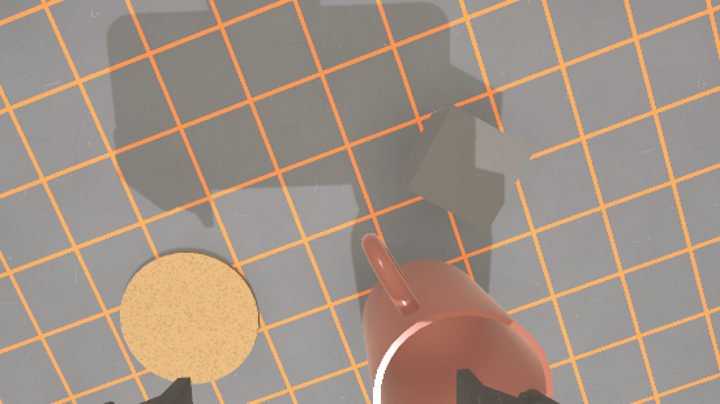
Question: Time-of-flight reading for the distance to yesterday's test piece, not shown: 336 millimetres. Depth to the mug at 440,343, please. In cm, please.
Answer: 26.8 centimetres.

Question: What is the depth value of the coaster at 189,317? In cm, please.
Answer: 25.7 centimetres.

